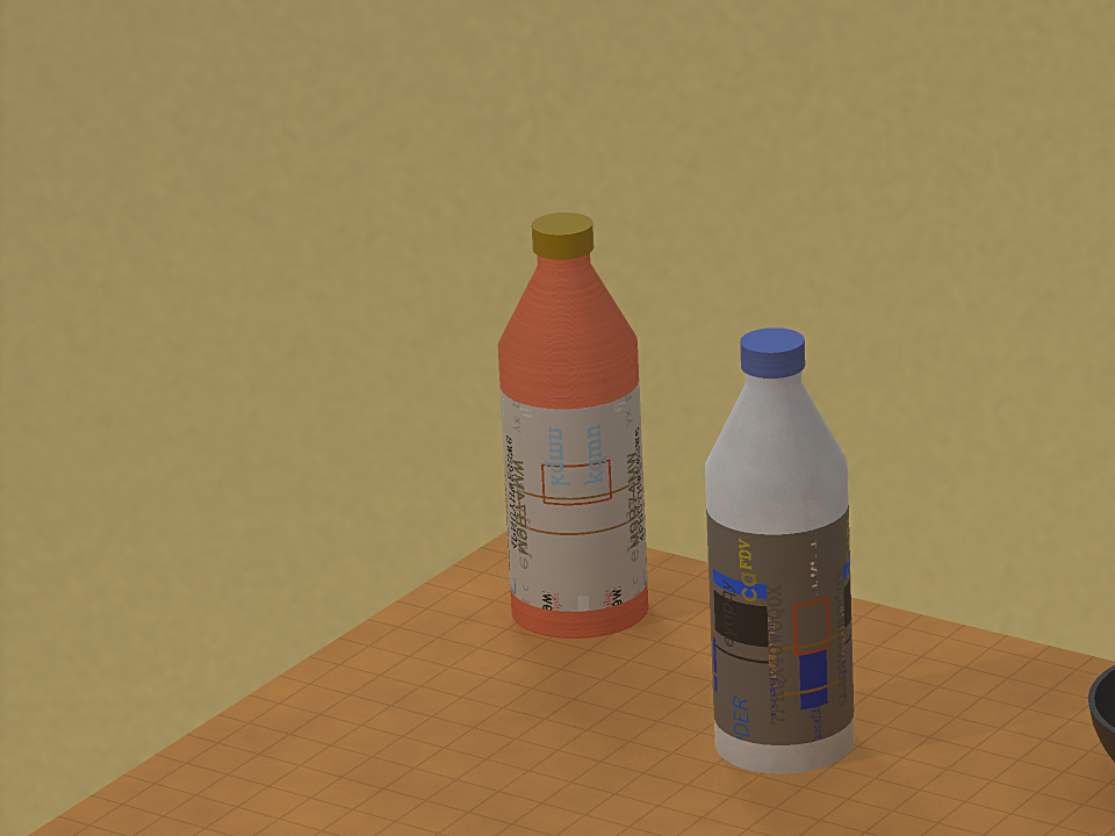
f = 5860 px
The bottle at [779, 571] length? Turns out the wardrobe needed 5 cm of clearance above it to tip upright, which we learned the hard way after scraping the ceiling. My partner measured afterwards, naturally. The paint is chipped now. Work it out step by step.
Depth ≈ 275.0 cm
Edge pixels: (772, 327), (785, 772)
Apparent size = √((785 - 772)² + (772 - 327)²) = 445 px
Physical size = depth × apparent size / focal length = 275.0 × 445 / 5860 = 20.9 cm
